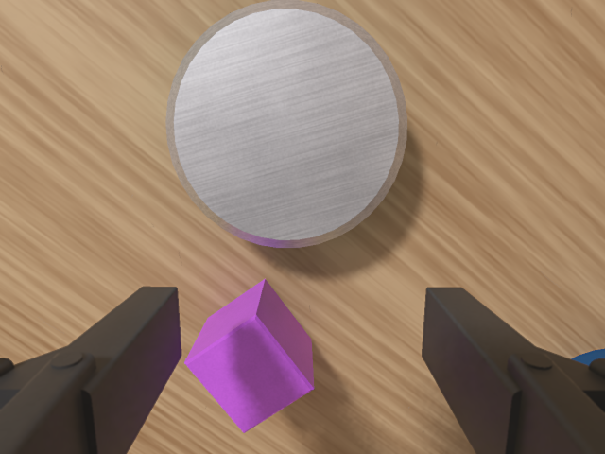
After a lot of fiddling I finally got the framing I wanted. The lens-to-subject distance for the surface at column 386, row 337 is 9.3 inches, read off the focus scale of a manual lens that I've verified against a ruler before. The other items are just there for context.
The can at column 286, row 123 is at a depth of 6.7 inches.
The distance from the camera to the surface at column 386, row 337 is 9.3 inches.
